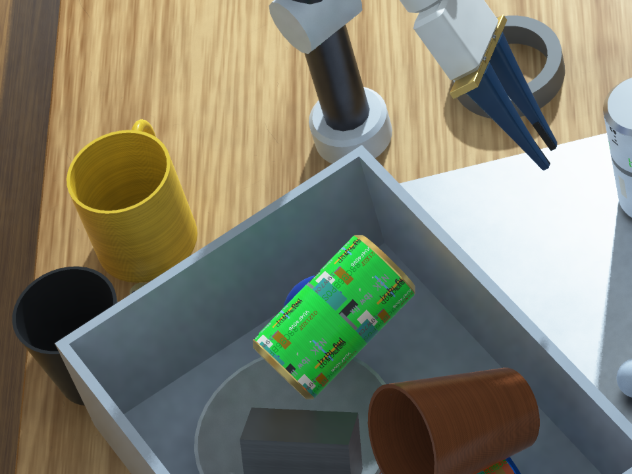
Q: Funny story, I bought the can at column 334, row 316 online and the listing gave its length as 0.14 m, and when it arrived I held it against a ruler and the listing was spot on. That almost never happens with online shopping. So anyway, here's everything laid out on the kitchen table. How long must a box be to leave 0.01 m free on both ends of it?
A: 0.16 m
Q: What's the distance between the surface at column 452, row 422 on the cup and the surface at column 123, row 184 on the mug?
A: 0.58 m
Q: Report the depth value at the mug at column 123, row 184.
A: 2.58 m
